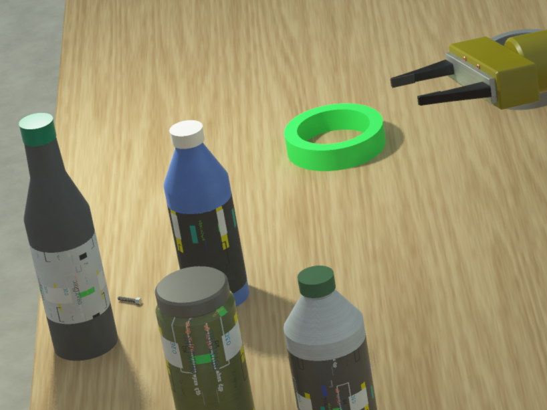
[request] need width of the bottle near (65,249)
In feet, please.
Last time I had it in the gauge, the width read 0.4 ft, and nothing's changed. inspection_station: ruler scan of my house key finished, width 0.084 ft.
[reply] 0.4 ft
